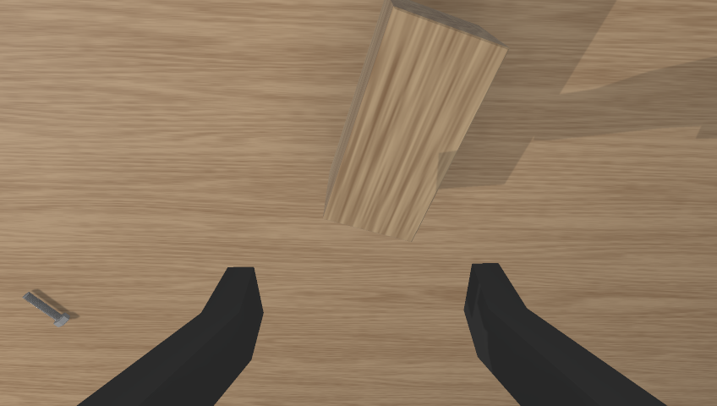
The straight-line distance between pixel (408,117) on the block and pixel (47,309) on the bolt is 26.7 centimeters.
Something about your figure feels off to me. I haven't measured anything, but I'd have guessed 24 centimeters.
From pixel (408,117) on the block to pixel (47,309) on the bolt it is 26.7 centimeters.
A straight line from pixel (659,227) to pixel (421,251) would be 13.3 centimeters long.
